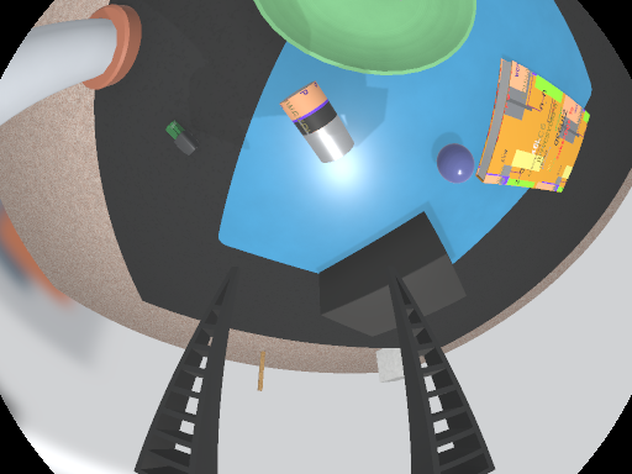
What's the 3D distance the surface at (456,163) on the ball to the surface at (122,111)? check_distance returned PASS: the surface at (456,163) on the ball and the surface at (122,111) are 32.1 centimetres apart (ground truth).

32.1 centimetres

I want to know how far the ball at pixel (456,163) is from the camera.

Approx. 15.4 centimetres

